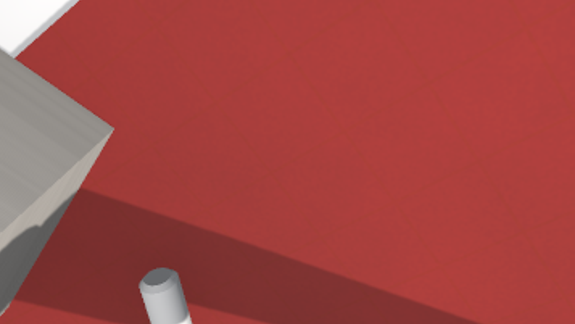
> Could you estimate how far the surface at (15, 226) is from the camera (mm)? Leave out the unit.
76
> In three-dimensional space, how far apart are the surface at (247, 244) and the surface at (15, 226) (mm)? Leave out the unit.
39
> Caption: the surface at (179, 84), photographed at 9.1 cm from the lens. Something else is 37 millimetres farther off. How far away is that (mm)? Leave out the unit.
128
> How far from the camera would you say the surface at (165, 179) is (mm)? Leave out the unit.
100
